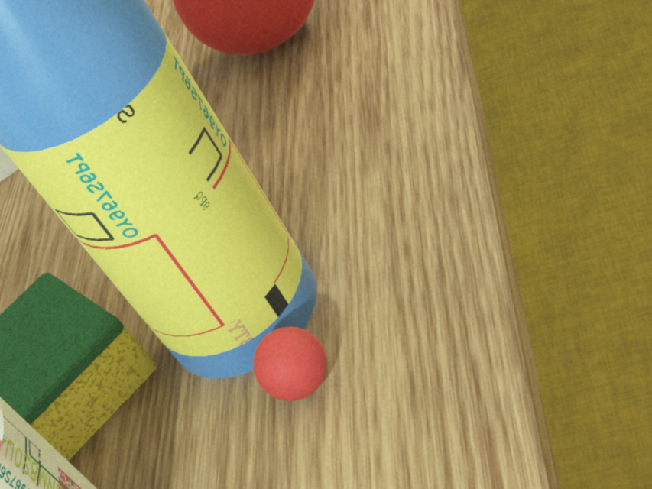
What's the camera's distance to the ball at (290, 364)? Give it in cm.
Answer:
approximately 35.7cm
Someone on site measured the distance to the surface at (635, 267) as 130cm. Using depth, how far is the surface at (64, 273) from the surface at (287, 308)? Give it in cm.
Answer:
approximately 14.5cm
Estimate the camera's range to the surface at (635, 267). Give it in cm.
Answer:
130cm
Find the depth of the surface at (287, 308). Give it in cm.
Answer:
approximately 38.4cm
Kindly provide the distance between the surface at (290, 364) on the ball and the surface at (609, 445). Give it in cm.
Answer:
approximately 88cm
